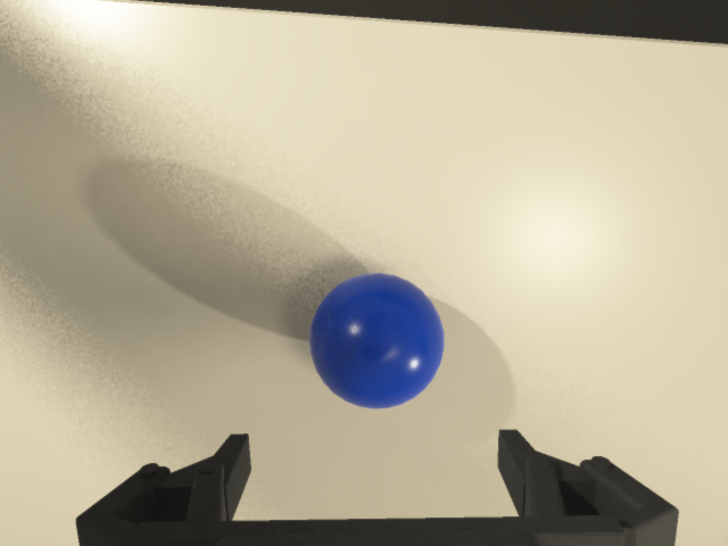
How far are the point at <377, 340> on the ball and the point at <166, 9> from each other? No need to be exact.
0.2 m

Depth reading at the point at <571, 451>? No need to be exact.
0.3 m

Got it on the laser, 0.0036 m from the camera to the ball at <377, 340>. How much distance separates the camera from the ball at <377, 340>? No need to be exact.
It looks closer to 0.23 m, so I'd double-check that 0.0036 m.

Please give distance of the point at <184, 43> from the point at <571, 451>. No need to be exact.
0.31 m

